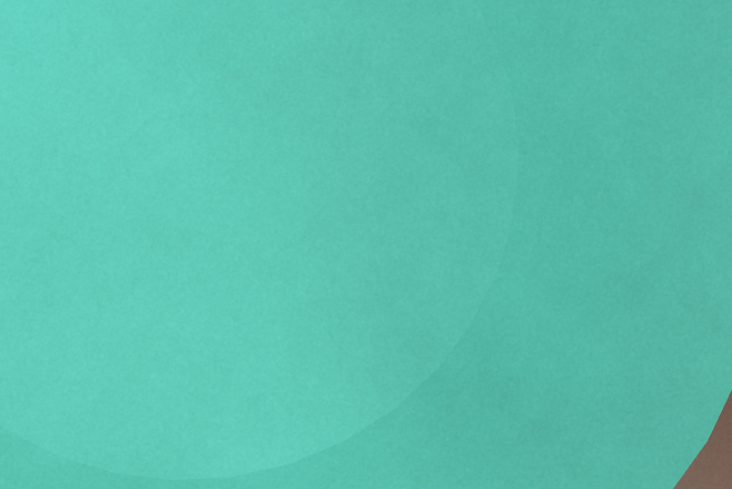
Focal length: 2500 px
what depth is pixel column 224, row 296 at 417 mm
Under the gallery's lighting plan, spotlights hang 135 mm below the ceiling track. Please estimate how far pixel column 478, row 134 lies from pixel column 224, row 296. 52 mm
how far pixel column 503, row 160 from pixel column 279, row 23 45 mm
